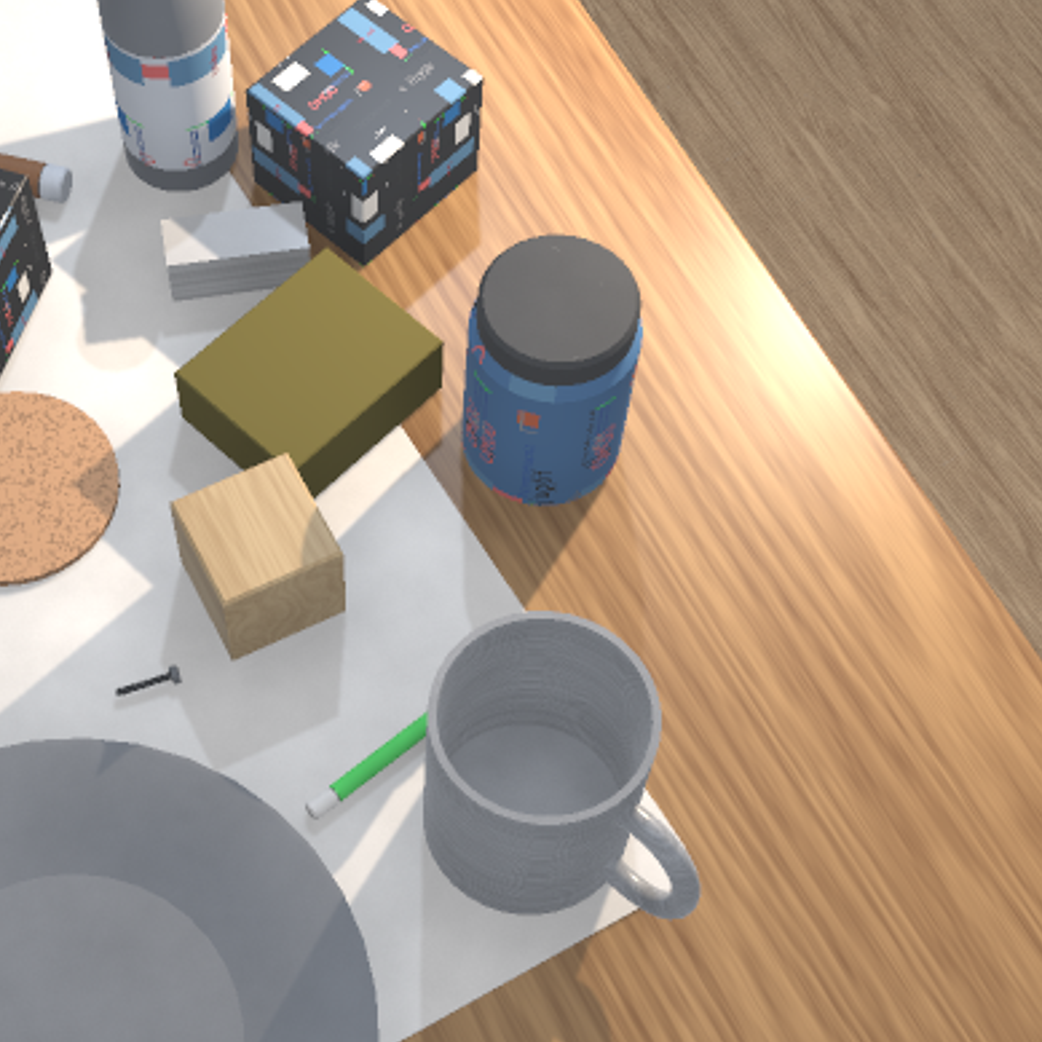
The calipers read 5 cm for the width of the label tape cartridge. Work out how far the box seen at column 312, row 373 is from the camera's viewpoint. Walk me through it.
Physical size ≈ 9.5 cm
Edge pixels: (225, 452), (395, 304)
Apparent size = √((395 − 225)² + (452 − 304)²) = 225 px
Focal length ≈ 1950 px
Distance = focal length × physical size ÷ apparent size = 1950 × 9.5 ÷ 225 = 82.3 cm
